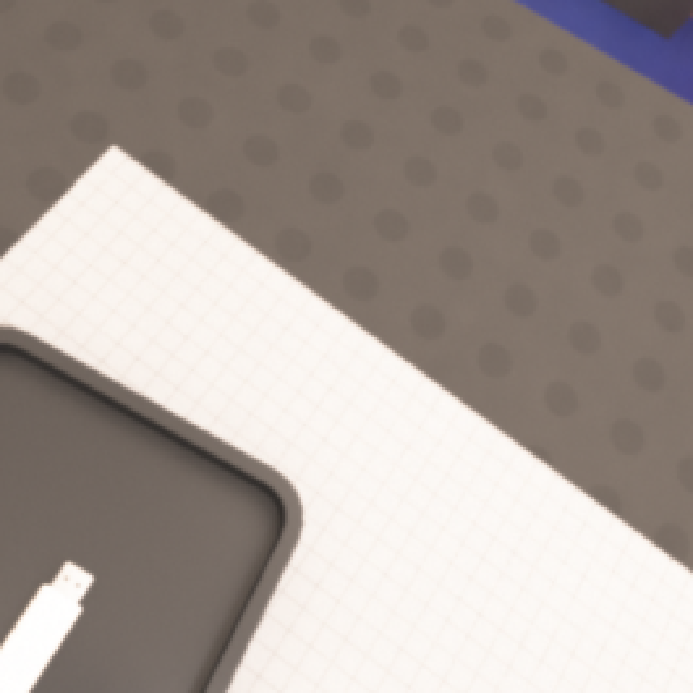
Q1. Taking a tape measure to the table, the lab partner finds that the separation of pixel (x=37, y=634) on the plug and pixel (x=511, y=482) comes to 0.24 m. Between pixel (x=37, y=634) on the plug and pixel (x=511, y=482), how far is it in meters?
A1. 0.24 m

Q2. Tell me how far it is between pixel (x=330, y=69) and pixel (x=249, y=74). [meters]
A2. 0.049 m

